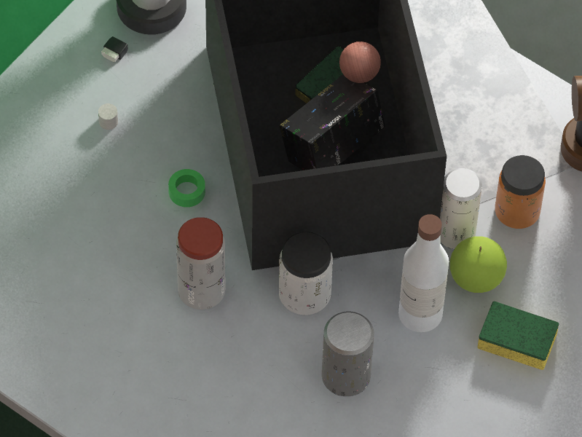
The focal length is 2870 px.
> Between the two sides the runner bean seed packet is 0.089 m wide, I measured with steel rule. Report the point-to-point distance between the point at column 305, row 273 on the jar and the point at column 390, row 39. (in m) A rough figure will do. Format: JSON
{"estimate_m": 0.4}
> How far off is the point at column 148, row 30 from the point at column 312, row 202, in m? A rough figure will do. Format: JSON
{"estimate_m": 0.5}
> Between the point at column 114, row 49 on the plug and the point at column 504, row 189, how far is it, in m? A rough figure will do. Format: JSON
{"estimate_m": 0.6}
